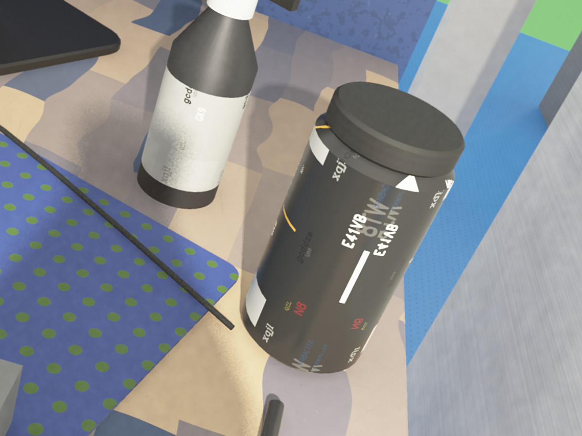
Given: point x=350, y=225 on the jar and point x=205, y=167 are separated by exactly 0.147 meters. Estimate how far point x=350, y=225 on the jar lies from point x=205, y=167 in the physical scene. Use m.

0.147 meters

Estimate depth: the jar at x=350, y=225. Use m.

0.324 meters

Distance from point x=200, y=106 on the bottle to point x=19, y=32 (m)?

0.22 meters

